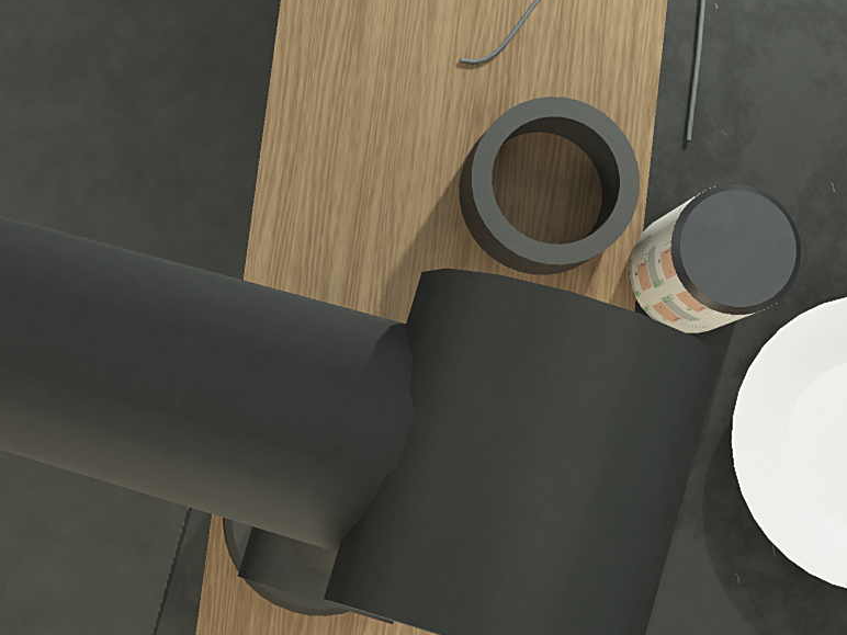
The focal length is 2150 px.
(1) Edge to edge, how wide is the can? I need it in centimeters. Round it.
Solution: 7
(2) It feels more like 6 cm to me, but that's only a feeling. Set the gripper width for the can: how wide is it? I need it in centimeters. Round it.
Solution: 7
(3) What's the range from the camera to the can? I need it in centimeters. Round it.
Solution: 119
